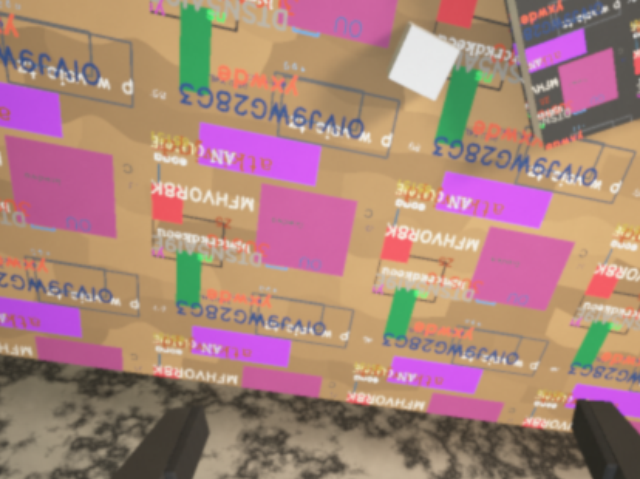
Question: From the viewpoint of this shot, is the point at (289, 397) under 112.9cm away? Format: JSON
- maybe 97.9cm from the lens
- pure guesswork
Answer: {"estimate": true}

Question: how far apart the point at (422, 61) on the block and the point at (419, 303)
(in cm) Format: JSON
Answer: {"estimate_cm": 18.9}

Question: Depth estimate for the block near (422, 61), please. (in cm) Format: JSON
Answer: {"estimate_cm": 29.5}

